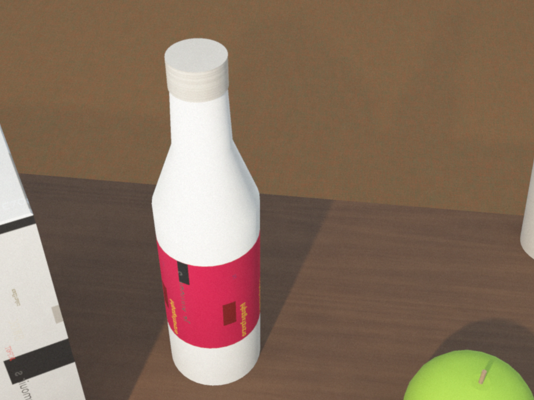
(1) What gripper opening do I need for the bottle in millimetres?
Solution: 58
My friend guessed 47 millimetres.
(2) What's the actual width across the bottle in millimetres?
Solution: 58
